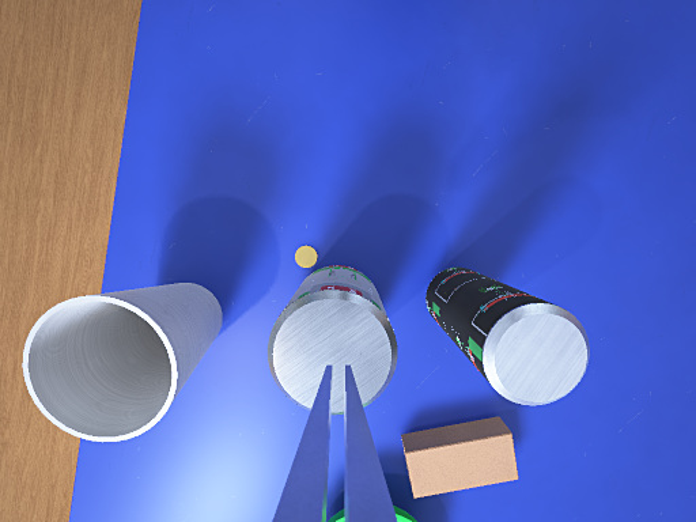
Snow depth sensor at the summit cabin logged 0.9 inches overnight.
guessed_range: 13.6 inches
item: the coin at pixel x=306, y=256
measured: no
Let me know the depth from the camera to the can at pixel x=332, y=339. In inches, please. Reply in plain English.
The can at pixel x=332, y=339 has a depth from the camera of 7.5 inches.
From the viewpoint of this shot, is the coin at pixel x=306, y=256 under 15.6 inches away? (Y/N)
Y
